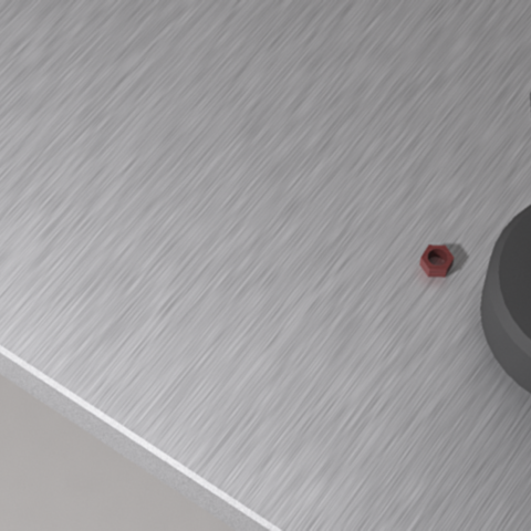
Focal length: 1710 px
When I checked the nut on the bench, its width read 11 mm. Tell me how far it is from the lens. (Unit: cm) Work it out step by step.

Actual size ≈ 1.1 cm, as given
Edge pixels: (420, 261), (453, 261)
Size in the image = 453 - 420 = 33 px
Distance from the camera = focal length * actual size / size in the image = 1710 * 1.1 / 33 = 57.0 cm
